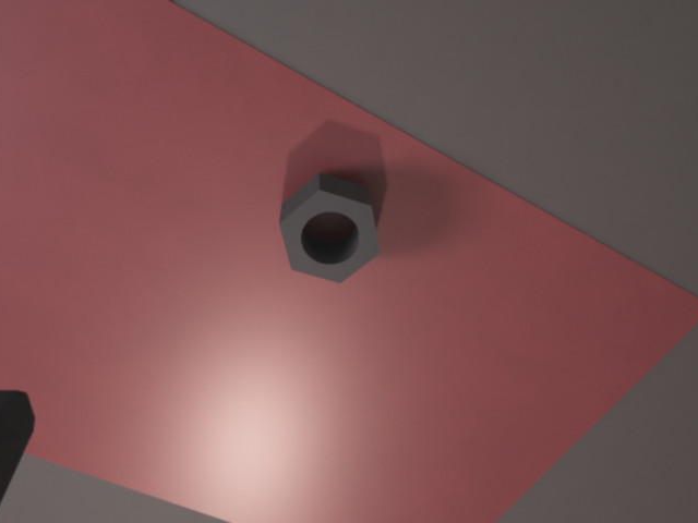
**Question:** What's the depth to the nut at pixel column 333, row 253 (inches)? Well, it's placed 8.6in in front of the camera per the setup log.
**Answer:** 8.6in

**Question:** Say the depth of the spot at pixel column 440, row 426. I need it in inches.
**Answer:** Around 10.8in

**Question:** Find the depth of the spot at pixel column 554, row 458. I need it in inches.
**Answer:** Around 11.3in

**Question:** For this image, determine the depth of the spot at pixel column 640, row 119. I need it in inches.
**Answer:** Around 8.2in

